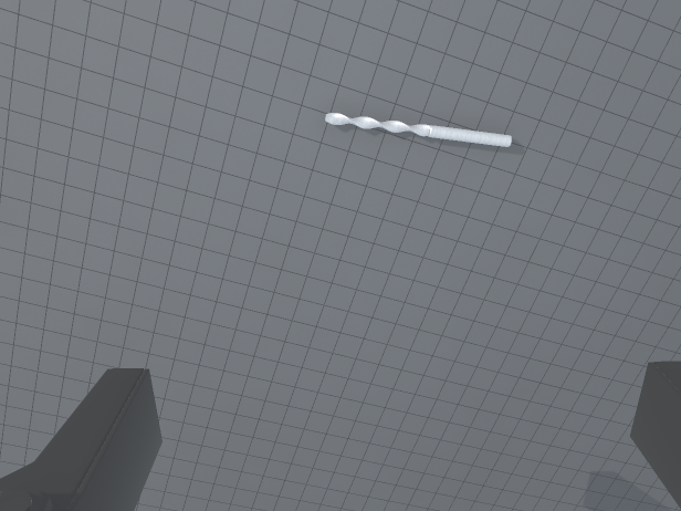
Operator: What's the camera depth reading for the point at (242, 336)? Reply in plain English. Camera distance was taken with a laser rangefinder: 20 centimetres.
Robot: The camera is 20 centimetres from the point at (242, 336).
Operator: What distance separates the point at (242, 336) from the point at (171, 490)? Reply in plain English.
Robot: Straight line: 8.1 centimetres.
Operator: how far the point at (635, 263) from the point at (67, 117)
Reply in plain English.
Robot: It comes to 20 centimetres.
